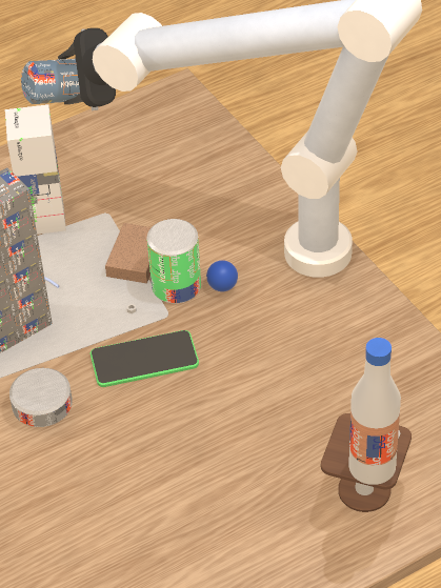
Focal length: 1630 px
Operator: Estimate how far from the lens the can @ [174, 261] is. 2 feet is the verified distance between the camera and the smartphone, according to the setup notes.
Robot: 7.7 feet
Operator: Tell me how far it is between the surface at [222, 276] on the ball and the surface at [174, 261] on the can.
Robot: 0.3 feet
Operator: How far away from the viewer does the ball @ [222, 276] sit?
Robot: 7.9 feet
